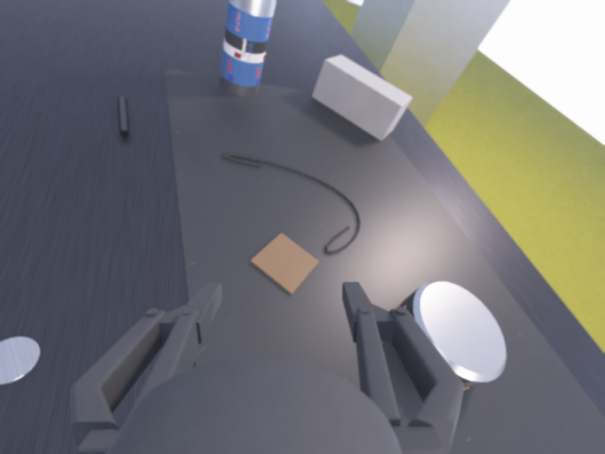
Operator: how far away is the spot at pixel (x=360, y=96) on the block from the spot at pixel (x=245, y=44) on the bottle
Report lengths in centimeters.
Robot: 18.3 cm
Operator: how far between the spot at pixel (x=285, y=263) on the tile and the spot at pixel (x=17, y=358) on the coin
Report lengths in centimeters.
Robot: 18.2 cm
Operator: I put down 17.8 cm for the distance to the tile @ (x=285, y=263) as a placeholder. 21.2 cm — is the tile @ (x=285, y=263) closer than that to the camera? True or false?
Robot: false
